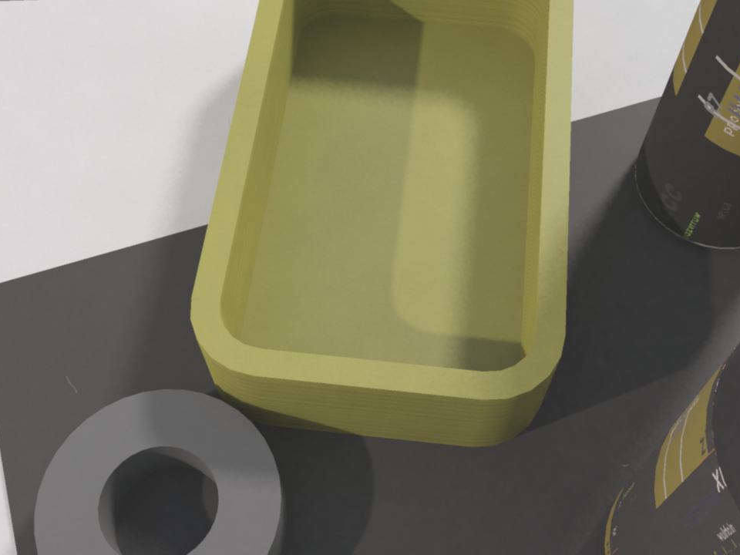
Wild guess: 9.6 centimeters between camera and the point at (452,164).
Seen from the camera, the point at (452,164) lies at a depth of 33.2 centimeters.
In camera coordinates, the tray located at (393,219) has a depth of 32.2 centimeters.
